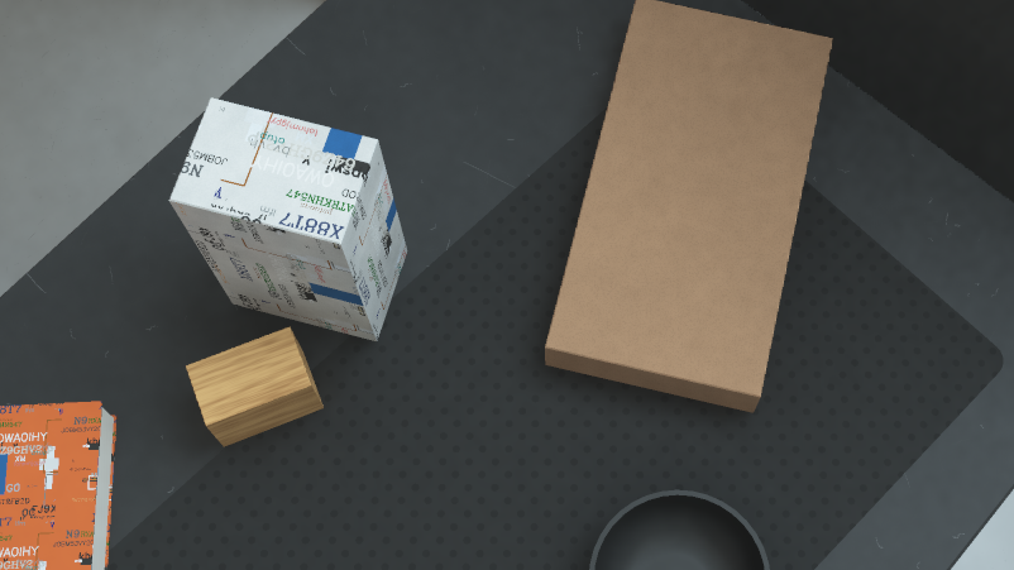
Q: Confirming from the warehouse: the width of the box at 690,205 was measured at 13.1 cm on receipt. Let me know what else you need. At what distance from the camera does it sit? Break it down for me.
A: Actual size ≈ 13.1 cm (given)
Endpoints: (589, 178), (795, 226)
Size in the image = sqrt((795 - 589)^2 + (226 - 178)^2) = 212 px
Focal length ≈ 1460 px
Depth = focal length * actual size / size in the image = 1460 * 13.1 / 212 = 90.2 cm
